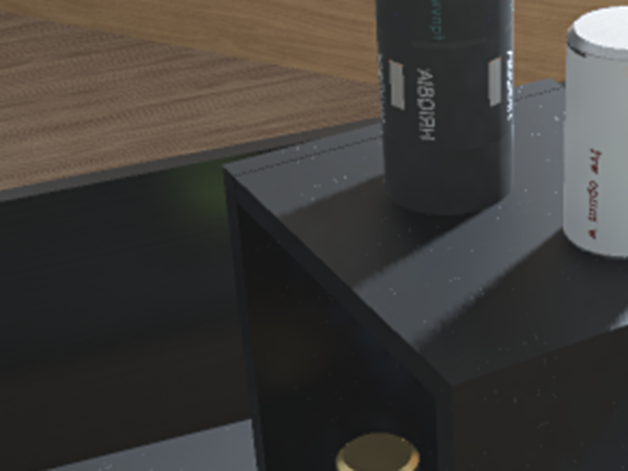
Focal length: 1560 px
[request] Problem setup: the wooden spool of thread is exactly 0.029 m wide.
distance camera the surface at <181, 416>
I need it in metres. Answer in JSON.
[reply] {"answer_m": 1.399}
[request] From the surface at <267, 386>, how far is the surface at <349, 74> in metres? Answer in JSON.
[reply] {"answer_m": 2.842}
